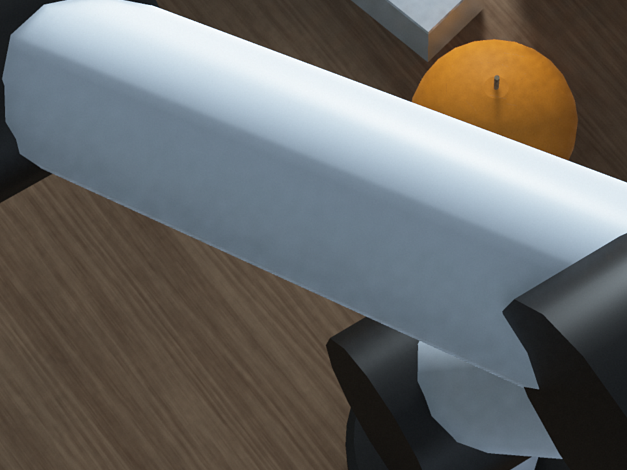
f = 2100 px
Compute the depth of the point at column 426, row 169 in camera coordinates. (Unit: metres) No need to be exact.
0.62 m.
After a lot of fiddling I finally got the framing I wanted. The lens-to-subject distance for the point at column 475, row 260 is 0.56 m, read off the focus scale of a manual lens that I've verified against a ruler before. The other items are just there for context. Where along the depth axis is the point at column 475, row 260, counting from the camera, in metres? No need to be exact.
0.56 m.
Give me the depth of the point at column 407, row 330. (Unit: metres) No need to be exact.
0.59 m.
